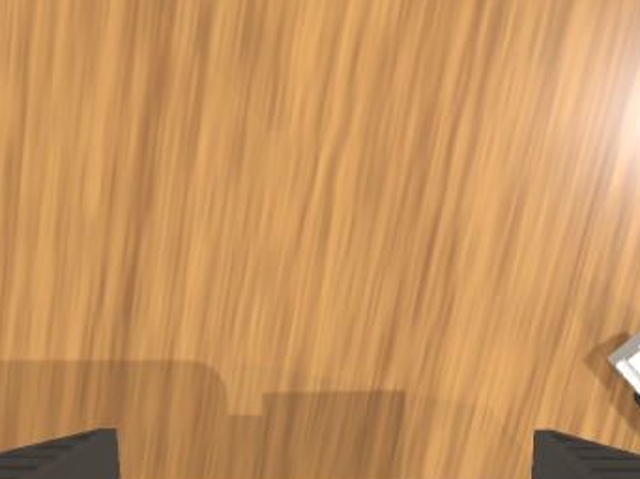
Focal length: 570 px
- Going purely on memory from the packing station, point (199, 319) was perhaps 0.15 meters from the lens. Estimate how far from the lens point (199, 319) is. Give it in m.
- 0.173 meters
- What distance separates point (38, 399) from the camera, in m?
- 0.182 meters
